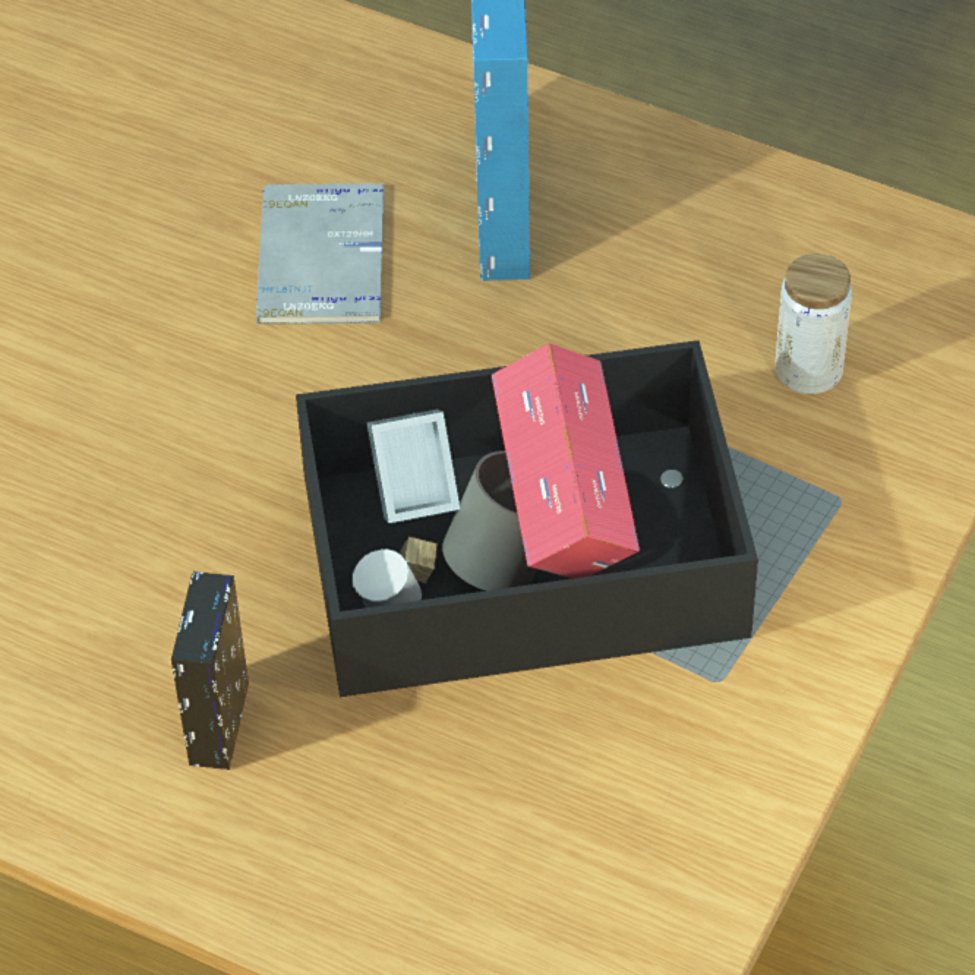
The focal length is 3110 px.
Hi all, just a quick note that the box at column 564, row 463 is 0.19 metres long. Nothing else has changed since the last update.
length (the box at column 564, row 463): 0.19 metres.
